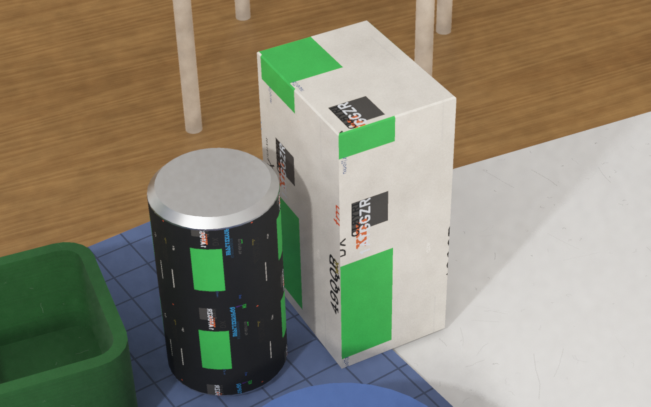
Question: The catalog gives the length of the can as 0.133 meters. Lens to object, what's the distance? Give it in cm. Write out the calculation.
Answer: Physical size ≈ 13.3 cm (given)
Endpoints: (211, 148), (223, 396)
Size in pixels = √((223 − 211)² + (396 − 148)²) = 248 px
Focal length ≈ 1320 px
Depth = focal length × physical size ÷ size in pixels = 1320 × 13.3 ÷ 248 = 70.8 cm
